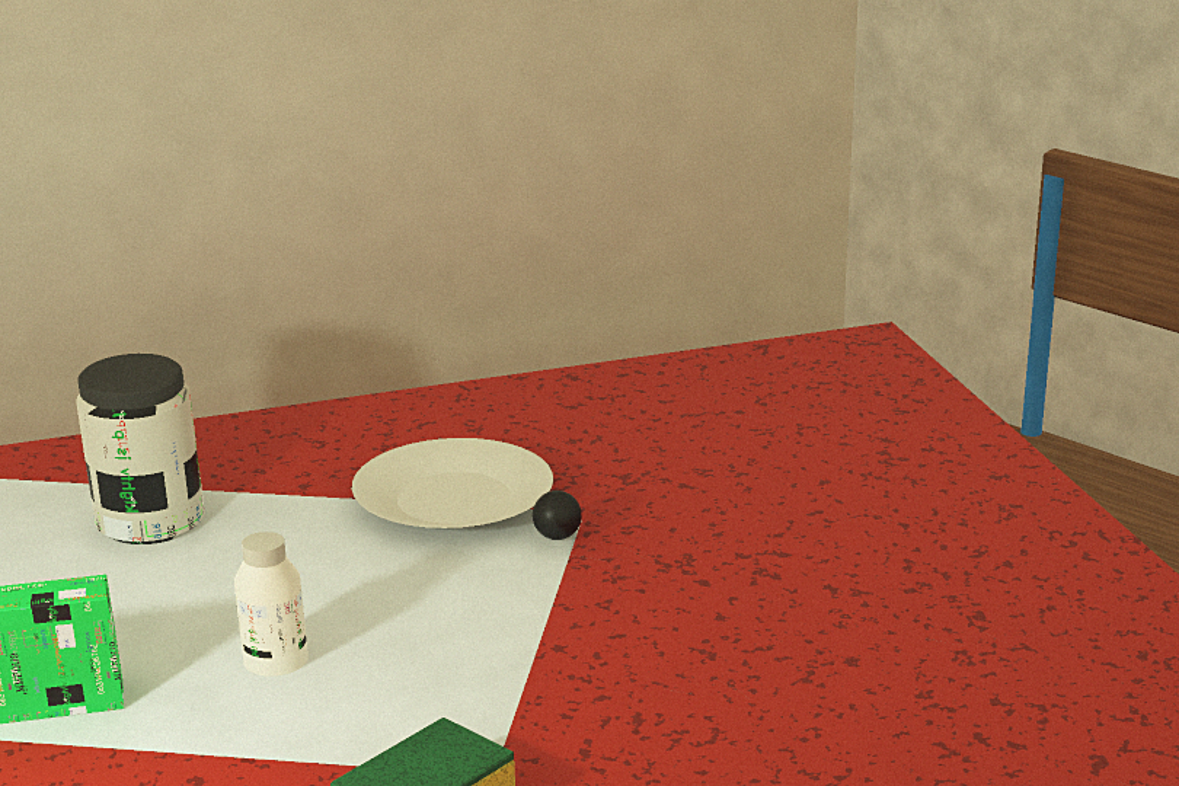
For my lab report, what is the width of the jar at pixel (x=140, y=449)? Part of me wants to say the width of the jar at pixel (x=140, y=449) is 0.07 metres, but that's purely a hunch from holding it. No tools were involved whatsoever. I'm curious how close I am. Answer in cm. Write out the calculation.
Depth: about 169.6 cm
Opposite edges: (84, 457), (195, 440)
Apparent size = sqrt((195 - 84)^2 + (457 - 440)^2) = 112 px
Focal length: about 2150 px
Real size = depth * apparent size / focal length = 169.6 * 112 / 2150 = 8.8 cm
